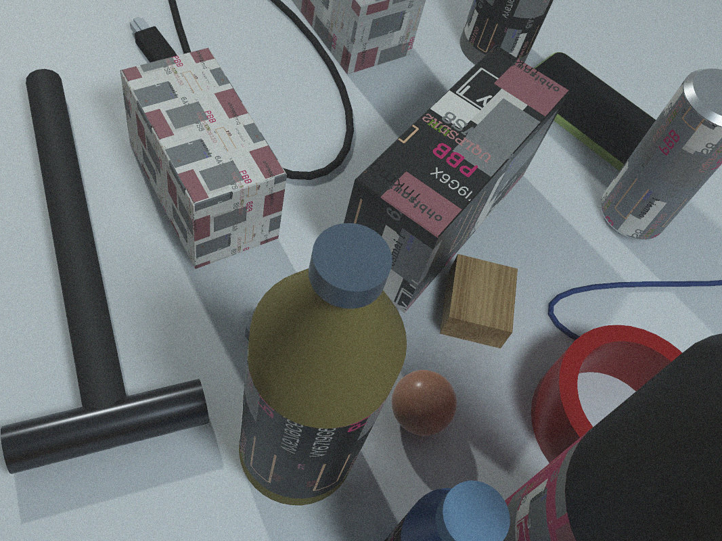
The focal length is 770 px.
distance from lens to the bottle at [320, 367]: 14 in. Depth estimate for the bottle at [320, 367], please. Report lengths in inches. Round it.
14 in
